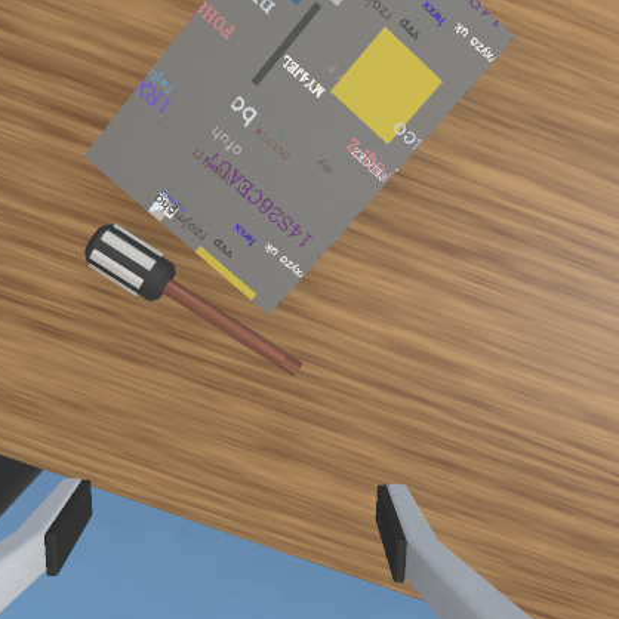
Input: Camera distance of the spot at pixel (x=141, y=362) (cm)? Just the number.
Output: 33
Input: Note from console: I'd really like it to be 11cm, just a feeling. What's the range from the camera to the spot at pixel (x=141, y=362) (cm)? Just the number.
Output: 33
